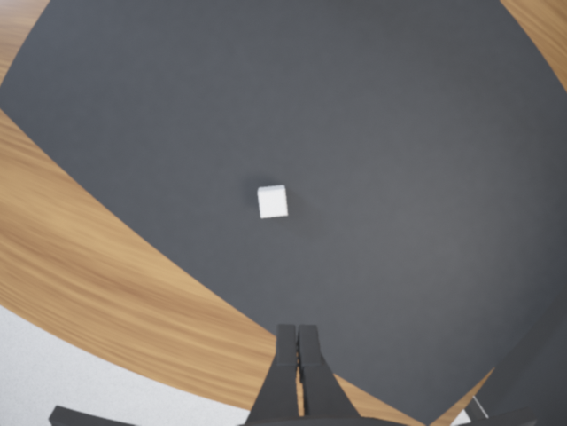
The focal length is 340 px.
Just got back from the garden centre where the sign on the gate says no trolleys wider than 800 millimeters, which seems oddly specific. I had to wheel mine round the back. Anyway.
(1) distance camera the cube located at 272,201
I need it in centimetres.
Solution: about 26 centimetres
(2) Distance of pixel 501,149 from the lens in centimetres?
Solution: about 27.6 centimetres
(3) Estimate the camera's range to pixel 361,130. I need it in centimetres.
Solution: about 26.9 centimetres
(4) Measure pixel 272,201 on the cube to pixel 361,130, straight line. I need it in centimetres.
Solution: about 9.5 centimetres
